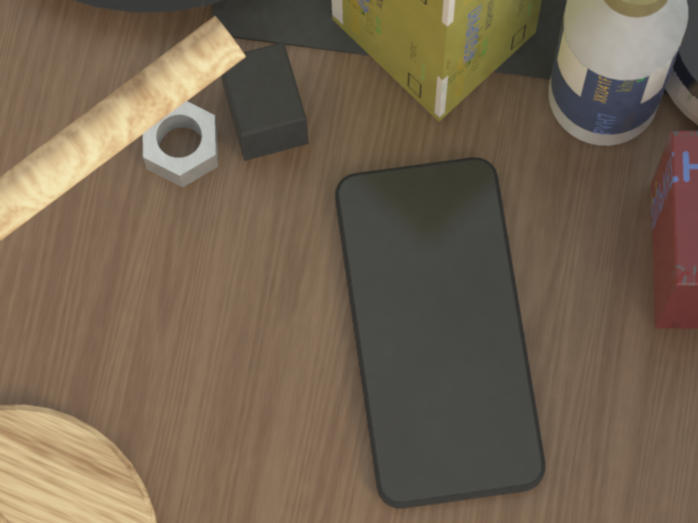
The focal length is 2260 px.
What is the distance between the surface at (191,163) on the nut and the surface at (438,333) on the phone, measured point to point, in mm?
Around 133 mm, point to point.
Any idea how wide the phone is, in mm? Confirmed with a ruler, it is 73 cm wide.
That 73 cm doesn't fit this picture. I'd estimate 73 mm.
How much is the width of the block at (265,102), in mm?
31 mm
